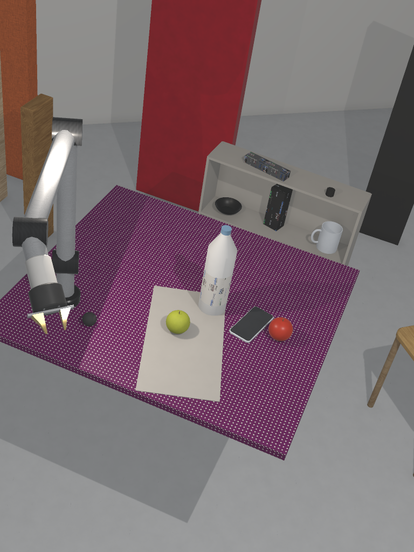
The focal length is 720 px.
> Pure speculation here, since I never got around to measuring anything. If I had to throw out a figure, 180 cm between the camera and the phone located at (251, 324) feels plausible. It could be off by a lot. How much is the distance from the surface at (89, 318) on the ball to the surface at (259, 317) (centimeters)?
54 cm
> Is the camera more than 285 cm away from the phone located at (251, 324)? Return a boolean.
false
